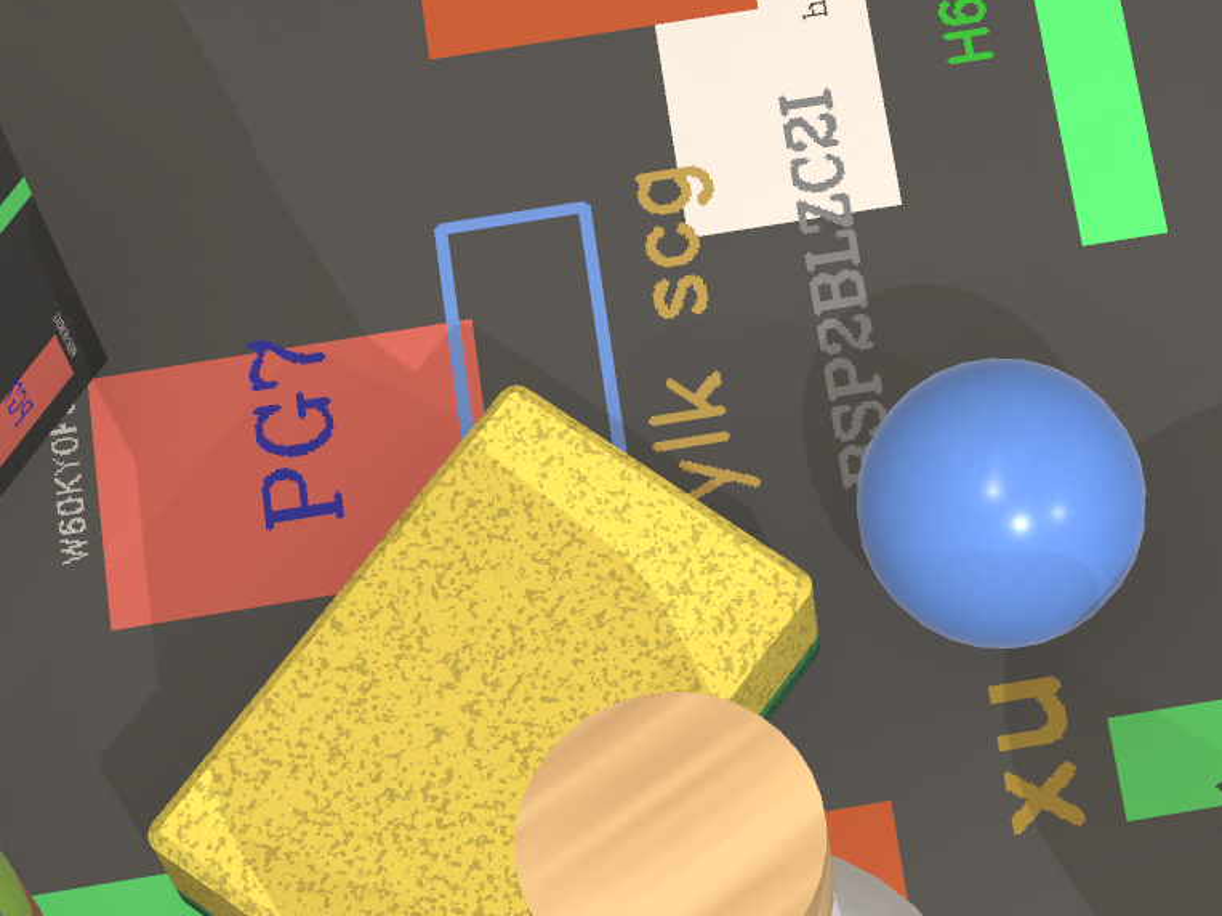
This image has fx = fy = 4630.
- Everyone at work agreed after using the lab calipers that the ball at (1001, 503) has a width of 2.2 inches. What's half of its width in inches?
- 1.1 inches.
